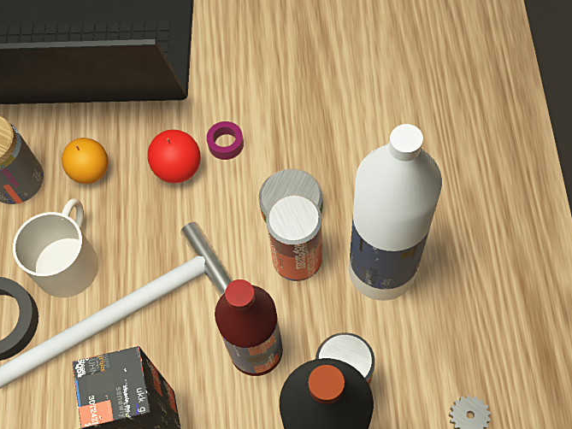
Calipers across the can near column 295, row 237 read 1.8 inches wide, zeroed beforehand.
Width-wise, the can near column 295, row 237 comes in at 1.8 inches.
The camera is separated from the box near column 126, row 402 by 21.8 inches.
